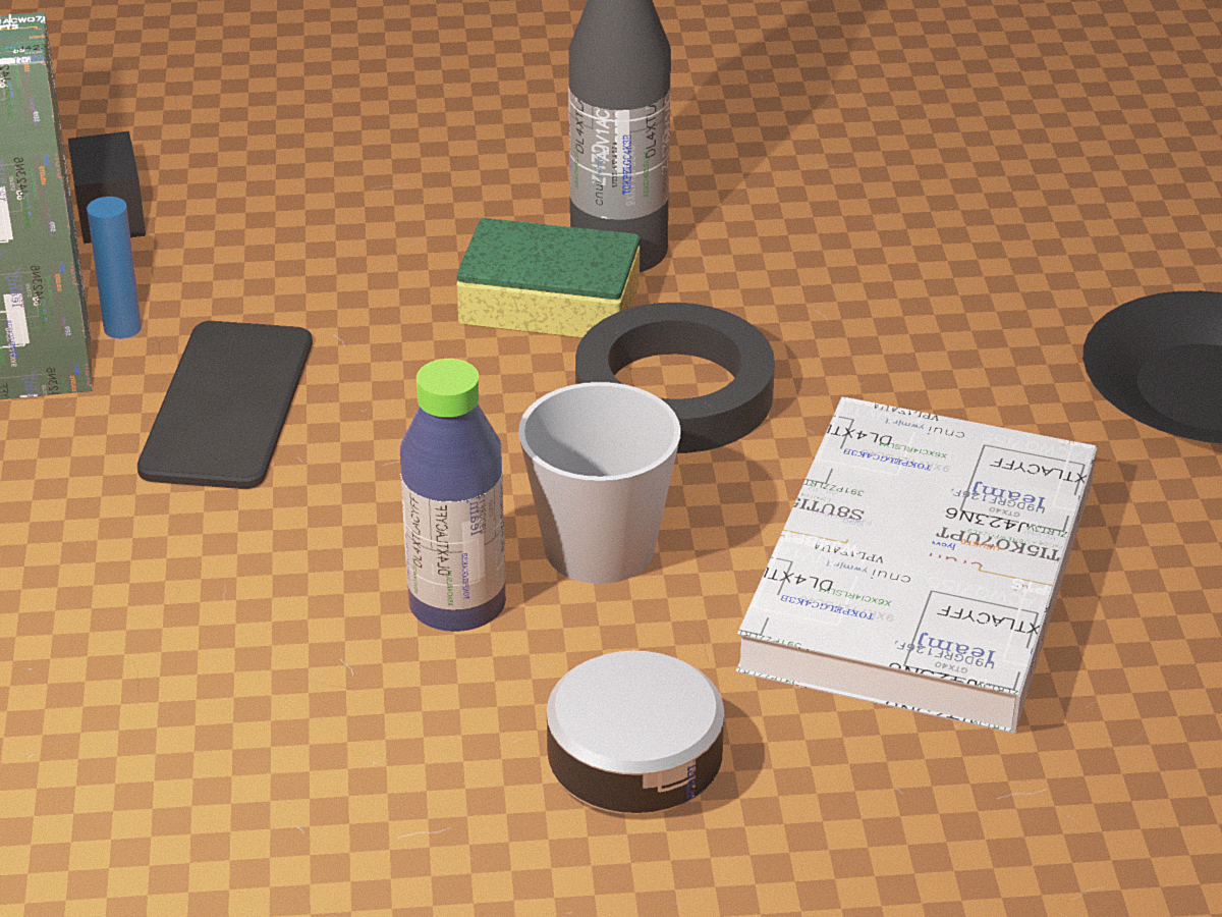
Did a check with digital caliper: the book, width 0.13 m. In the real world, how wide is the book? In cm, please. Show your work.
Physical size = 13.0 cm, as given
There's nothing to calculate: the width is 13.0 cm.
